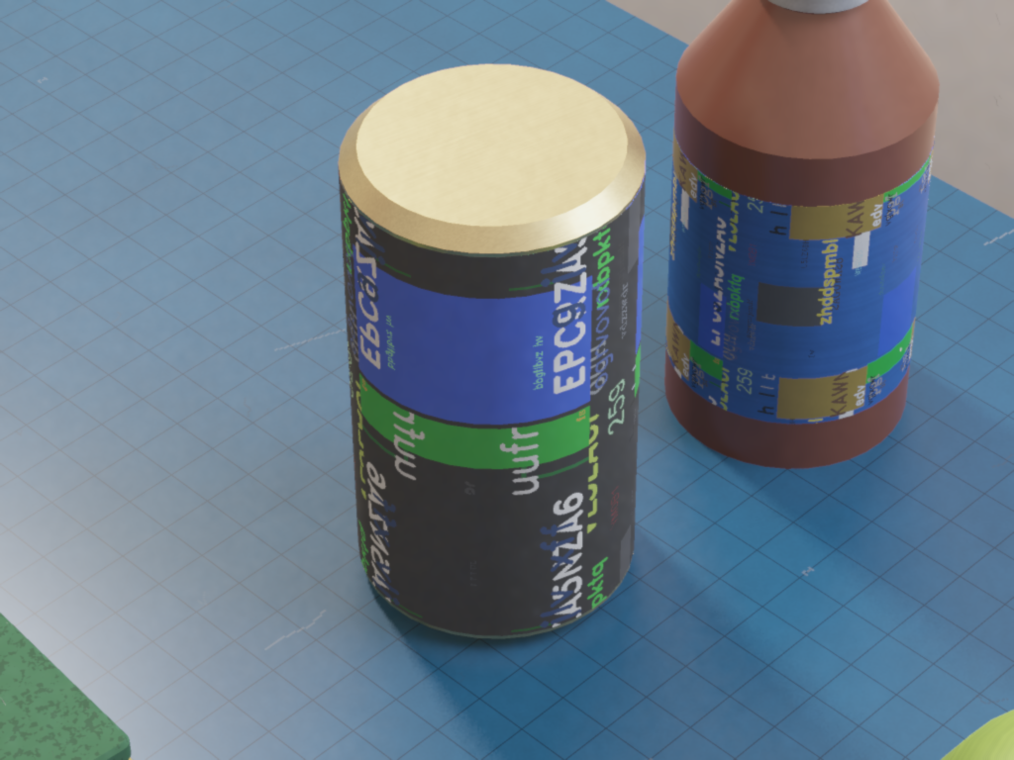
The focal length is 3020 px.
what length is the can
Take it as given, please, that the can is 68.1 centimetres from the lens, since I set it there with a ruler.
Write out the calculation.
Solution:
Distance from the camera = 68.1 cm (your figure)
Edges: (491, 64), (491, 637)
Size in pixels = 637 - 64 = 573 px
Actual size = distance from the camera * size in pixels / focal length = 68.1 * 573 / 3020 = 12.9 cm
